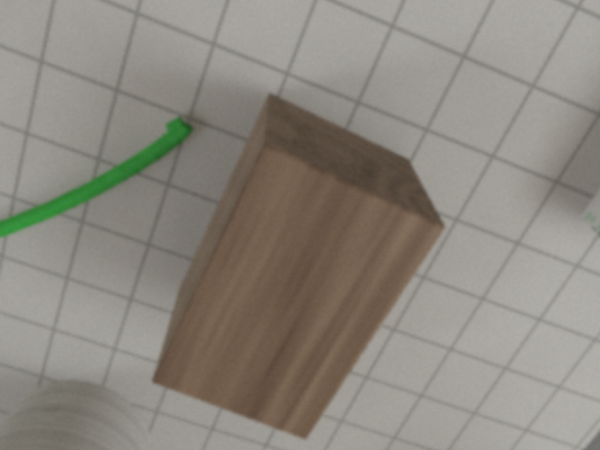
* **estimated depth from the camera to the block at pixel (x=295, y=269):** 16.7 centimeters
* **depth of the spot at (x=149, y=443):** 25.7 centimeters
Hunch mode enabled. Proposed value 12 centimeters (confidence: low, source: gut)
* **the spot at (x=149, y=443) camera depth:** 25.7 centimeters
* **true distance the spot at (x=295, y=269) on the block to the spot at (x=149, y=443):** 13.4 centimeters
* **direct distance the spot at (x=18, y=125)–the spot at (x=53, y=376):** 10.1 centimeters
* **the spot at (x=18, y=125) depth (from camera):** 20.8 centimeters
